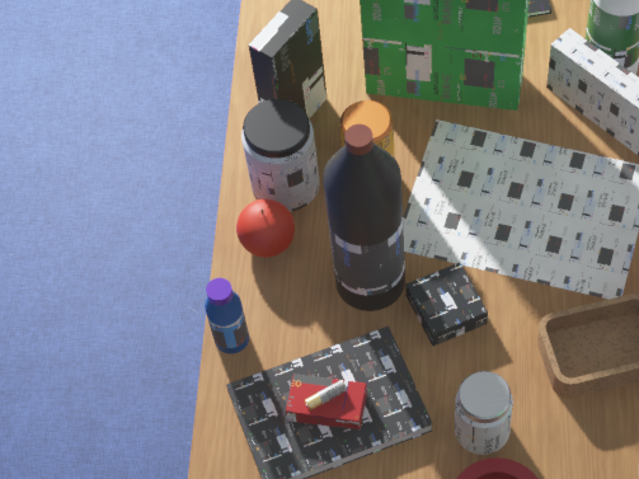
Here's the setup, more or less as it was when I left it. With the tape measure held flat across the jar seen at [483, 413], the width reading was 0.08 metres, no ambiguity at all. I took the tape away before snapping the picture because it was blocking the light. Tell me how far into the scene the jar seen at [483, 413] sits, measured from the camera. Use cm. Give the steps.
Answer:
Actual span ≈ 8.0 cm (your figure)
Endpoints: (455, 412), (511, 412)
Span in the image = 511 − 455 = 56 px
Focal length ≈ 1470 px
Distance from the camera = focal length × actual span / span in the image = 1470 × 8.0 / 56 = 210.0 cm
